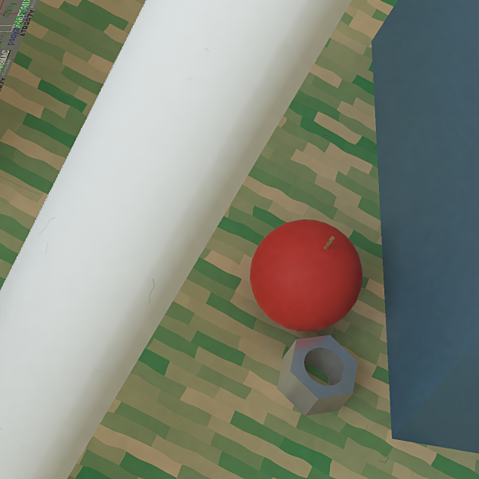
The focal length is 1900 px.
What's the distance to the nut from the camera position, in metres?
It's 1.089 m away.

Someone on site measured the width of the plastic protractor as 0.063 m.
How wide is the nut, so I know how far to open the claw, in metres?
I'd say 0.043 m.

